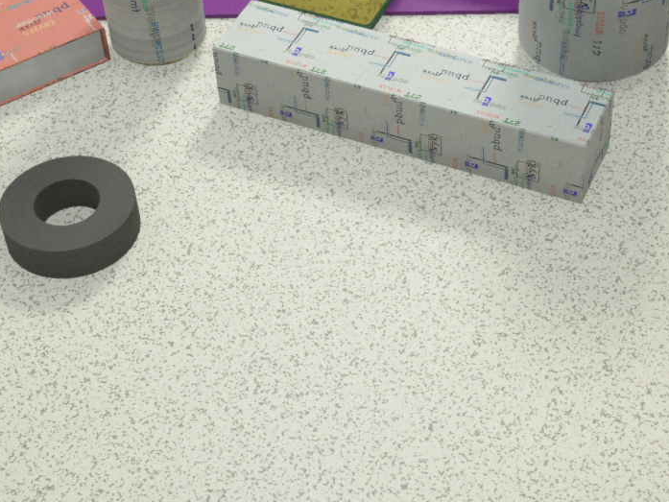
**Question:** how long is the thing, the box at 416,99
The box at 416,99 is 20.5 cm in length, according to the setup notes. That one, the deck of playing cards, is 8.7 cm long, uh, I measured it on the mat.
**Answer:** 20.5 cm

